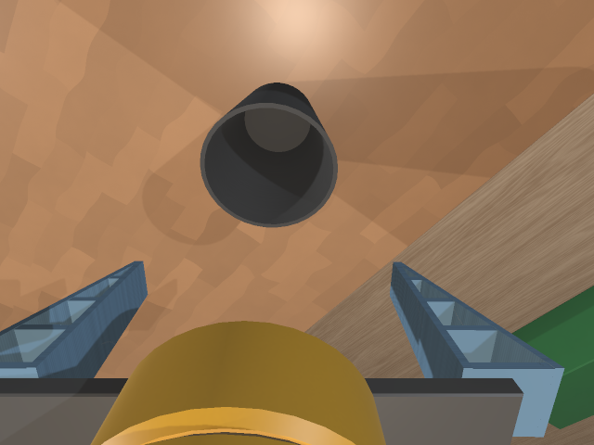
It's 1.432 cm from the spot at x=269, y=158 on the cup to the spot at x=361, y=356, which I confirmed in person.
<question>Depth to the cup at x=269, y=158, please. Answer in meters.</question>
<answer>Estimated at 0.334 metres.</answer>
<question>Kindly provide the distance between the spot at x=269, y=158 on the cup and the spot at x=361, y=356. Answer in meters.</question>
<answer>That 1.432 cm doesn't fit this picture. I'd estimate 1.432 metres.</answer>
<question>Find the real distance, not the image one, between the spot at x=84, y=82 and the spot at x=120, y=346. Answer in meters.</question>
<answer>Close to 0.359 metres.</answer>
